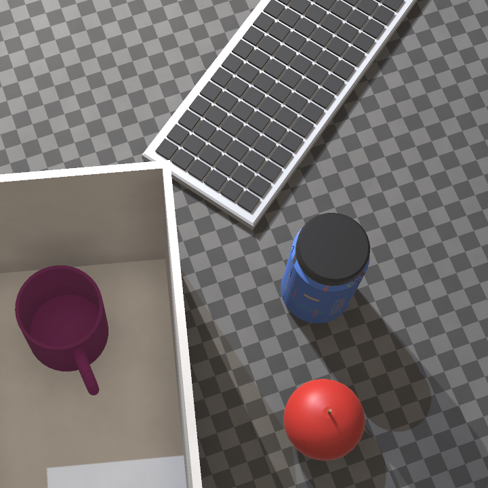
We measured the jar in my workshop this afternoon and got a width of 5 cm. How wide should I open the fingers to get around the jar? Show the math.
Physical size = 5.0 cm, as given
No estimate is needed, so the answer is 5.0 cm.
